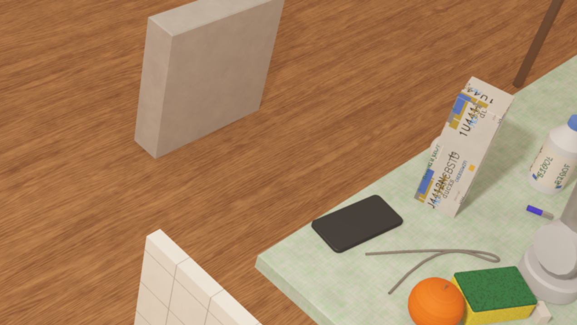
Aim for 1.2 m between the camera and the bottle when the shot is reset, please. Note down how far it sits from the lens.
Looks like 1.44 m.
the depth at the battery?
Somewhere near 1.44 m.
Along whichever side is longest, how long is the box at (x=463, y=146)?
That's around 0.22 m.
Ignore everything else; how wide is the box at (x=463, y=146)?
Probably around 0.08 m.
